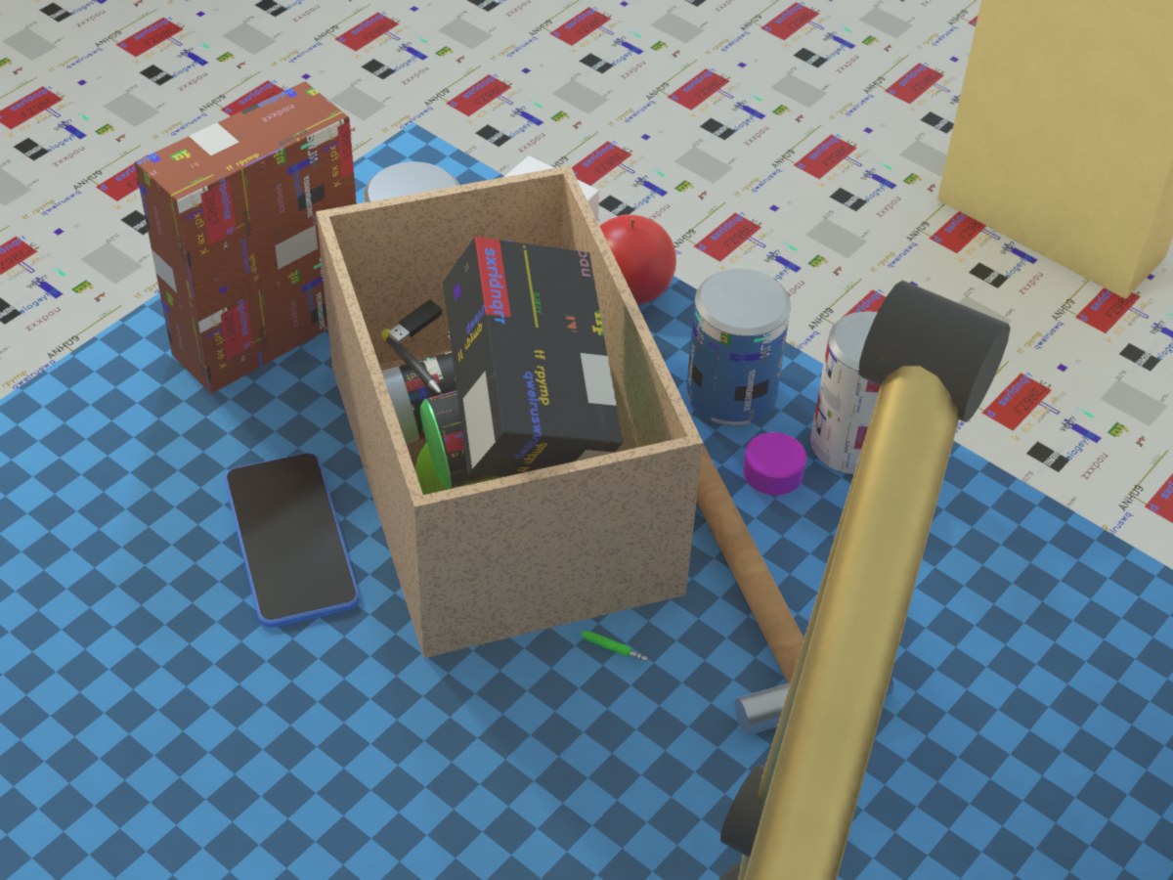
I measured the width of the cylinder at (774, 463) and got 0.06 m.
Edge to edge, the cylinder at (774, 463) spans 0.06 m.
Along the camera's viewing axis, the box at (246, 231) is 1.85 m out.
